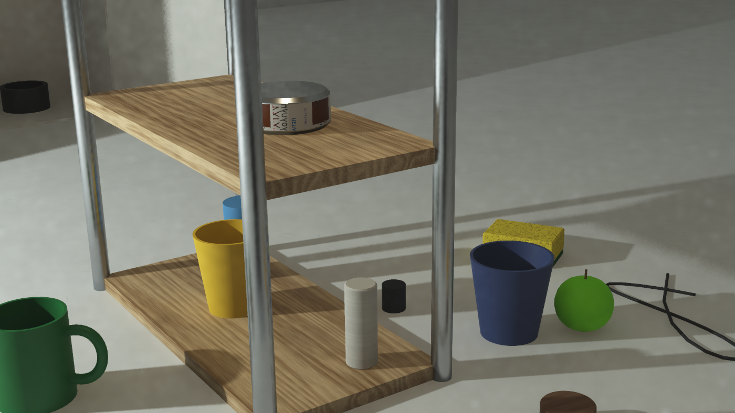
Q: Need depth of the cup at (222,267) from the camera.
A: The cup at (222,267) has a depth from the camera of 102 cm.
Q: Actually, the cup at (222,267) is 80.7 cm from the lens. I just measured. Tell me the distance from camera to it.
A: The z-distance from the camera to the cup at (222,267) is 80.7 cm.
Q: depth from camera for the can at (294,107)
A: The camera depth at the can at (294,107) is 71.7 cm.
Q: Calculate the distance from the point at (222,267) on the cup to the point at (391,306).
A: The point at (222,267) on the cup and the point at (391,306) are 15.4 cm apart.
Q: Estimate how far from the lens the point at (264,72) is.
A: The point at (264,72) has a depth from the camera of 186.9 cm.
